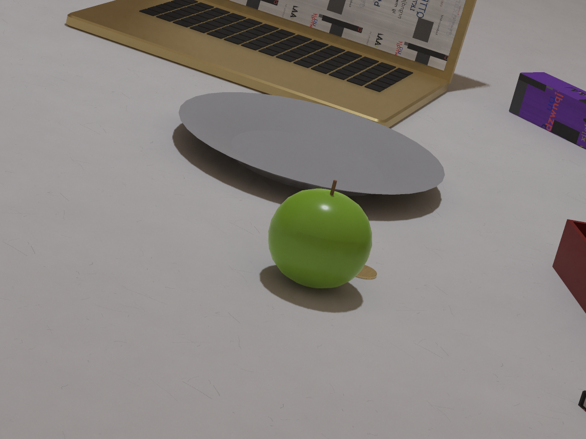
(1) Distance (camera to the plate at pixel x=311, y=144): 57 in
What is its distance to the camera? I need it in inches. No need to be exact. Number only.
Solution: 57
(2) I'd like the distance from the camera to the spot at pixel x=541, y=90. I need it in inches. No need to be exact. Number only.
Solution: 67
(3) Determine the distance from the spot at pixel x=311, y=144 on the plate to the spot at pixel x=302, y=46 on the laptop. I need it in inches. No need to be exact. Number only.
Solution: 12
